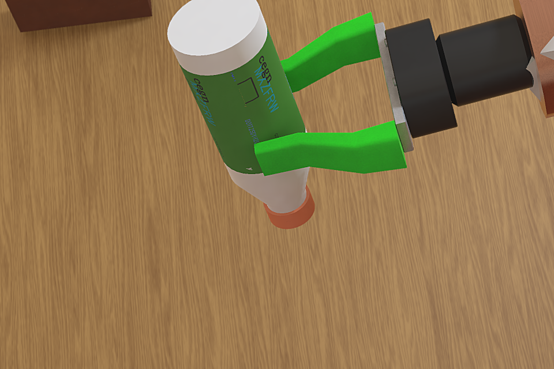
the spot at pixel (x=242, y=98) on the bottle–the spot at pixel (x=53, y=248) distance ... 121.9 cm
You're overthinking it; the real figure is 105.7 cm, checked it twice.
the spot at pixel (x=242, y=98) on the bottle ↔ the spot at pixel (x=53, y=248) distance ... 105.7 cm
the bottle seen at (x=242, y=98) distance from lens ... 65.7 cm
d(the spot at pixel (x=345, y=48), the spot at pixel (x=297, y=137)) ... 6.9 cm
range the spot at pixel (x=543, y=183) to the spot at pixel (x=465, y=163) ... 9.6 cm
